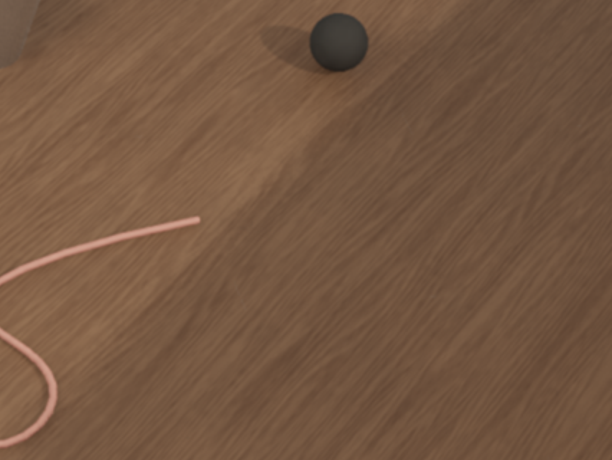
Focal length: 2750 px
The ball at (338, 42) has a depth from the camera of 1.97 meters.
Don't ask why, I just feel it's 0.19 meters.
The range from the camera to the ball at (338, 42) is 1.97 meters.
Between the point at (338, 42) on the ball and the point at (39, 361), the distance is 0.38 meters.
